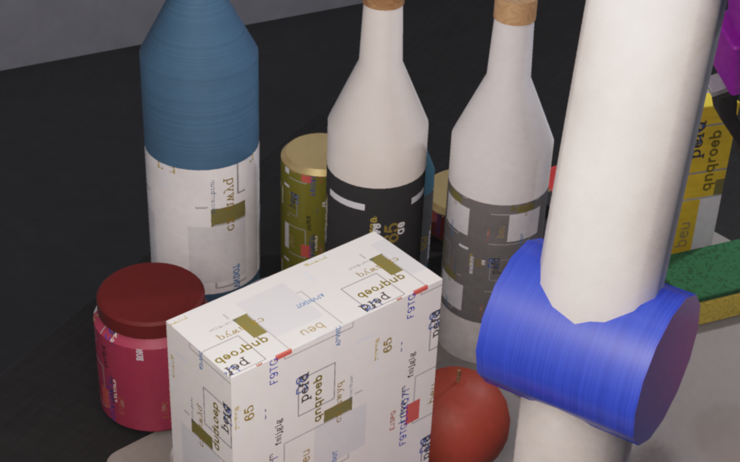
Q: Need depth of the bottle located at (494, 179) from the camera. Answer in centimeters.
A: 106.2
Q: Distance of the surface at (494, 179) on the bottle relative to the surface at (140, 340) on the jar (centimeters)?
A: 27.9
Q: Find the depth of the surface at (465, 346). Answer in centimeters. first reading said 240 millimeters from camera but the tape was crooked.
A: 115.3
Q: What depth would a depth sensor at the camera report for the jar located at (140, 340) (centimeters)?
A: 102.8
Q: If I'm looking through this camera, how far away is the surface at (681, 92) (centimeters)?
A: 75.5
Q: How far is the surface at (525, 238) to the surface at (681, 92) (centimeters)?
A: 35.4
